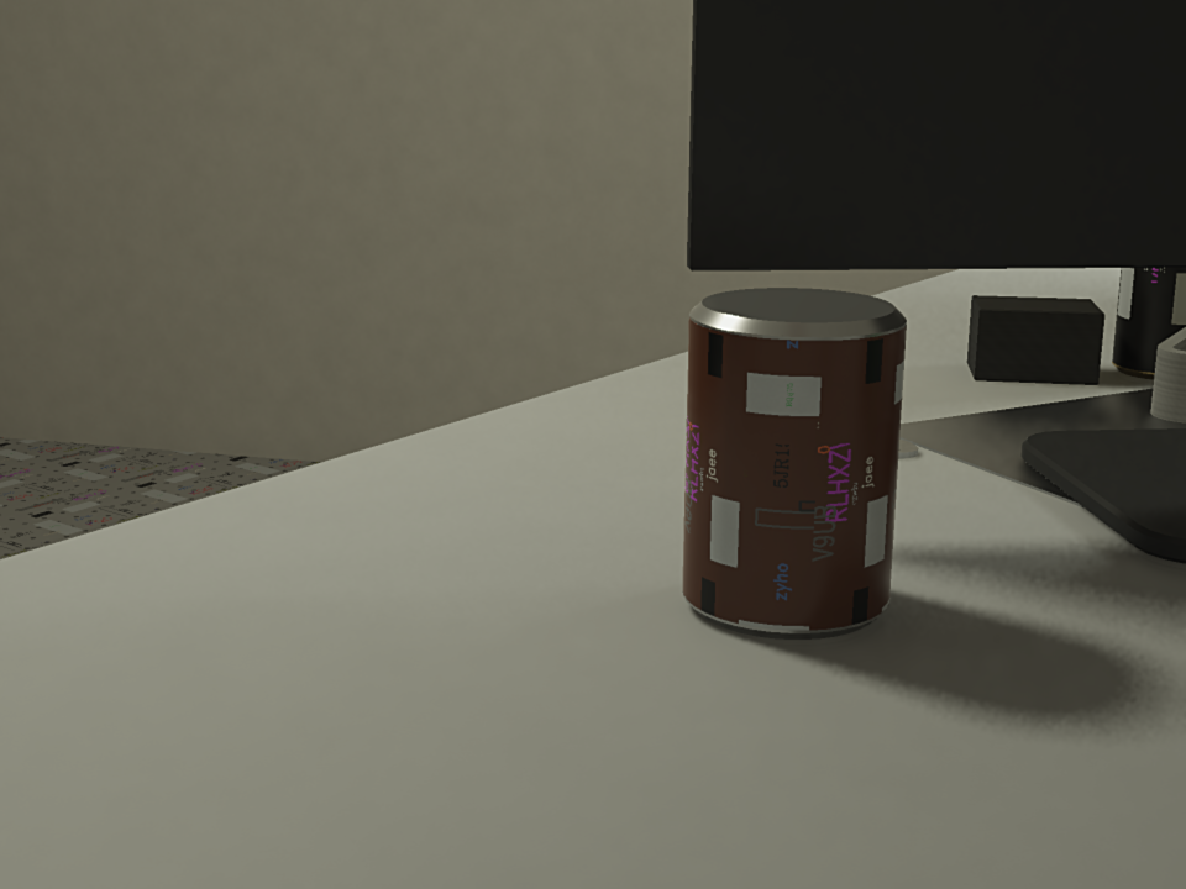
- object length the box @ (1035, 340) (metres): 0.073
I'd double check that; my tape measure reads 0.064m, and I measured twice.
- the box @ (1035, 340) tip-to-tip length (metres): 0.064
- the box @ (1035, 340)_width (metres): 0.043
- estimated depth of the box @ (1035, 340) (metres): 0.797
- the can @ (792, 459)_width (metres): 0.063
